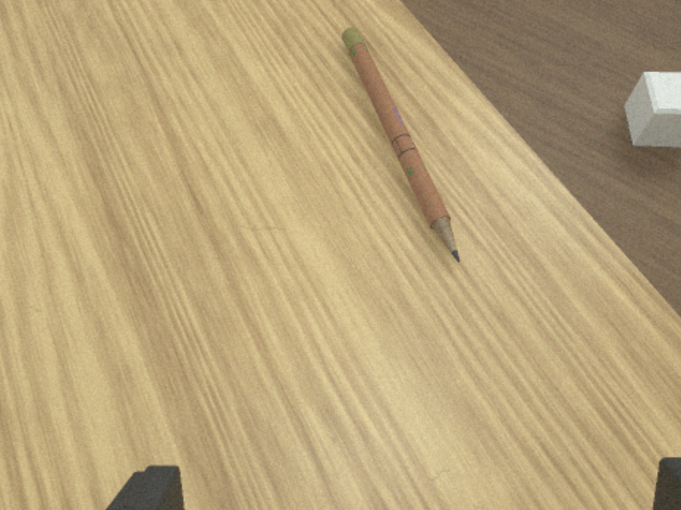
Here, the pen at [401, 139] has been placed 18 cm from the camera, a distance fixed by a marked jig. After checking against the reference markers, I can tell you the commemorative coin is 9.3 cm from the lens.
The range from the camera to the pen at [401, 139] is 18 cm.
